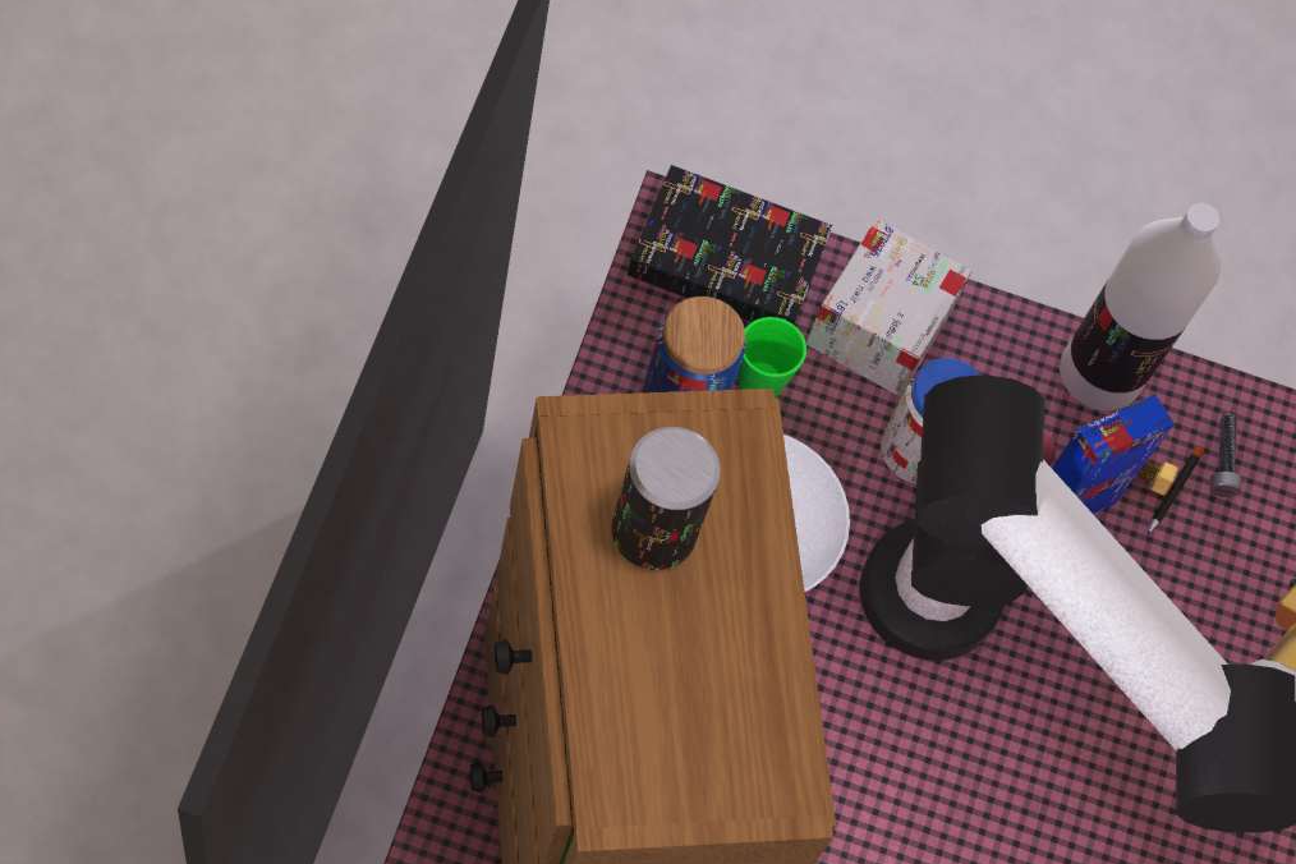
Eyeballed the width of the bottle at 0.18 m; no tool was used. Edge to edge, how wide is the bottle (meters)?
0.08 m or so.
